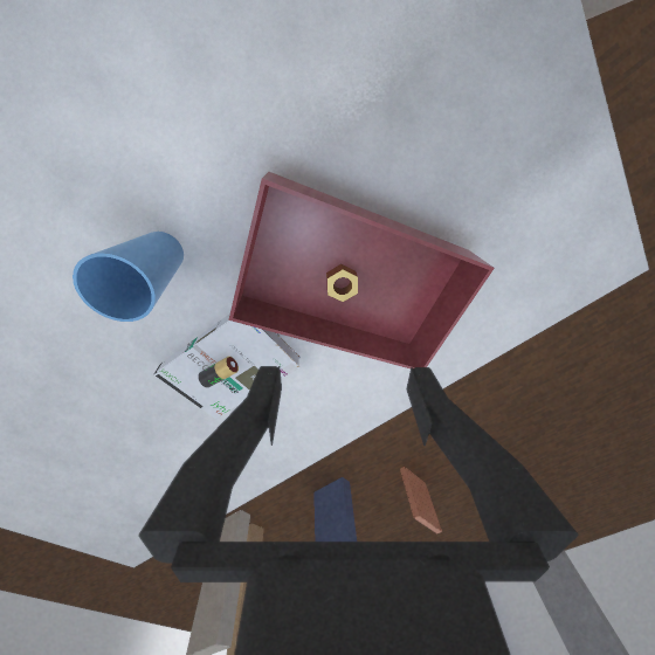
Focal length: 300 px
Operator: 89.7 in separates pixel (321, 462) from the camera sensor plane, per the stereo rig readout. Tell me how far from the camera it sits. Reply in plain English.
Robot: The camera sees pixel (321, 462) at a depth of 89.7 in.
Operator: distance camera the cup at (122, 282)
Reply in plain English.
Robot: Relative to the camera, the cup at (122, 282) sits at a depth of 13.6 in.
